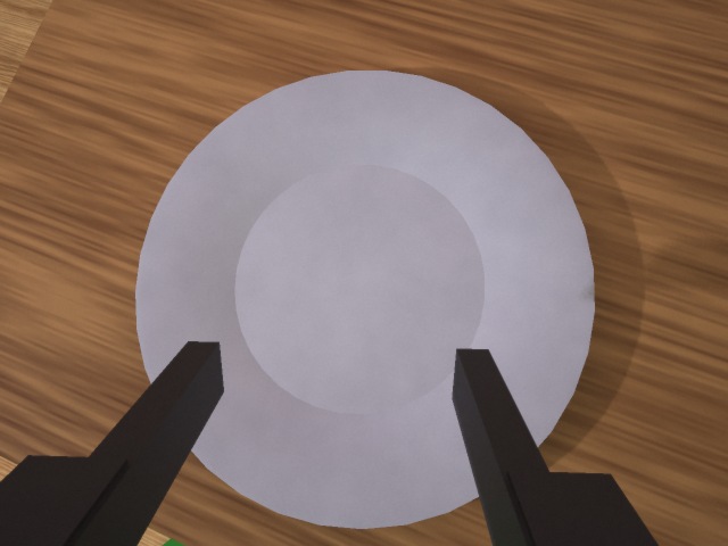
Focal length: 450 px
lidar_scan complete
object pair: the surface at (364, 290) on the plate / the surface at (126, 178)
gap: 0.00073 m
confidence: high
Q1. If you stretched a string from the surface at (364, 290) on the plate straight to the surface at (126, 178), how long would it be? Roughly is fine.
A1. 0.00073 m can't be right. It looks like about 0.15 m.

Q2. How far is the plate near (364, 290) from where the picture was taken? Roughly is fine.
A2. 0.23 m

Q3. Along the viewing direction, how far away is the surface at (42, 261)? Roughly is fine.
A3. 0.25 m

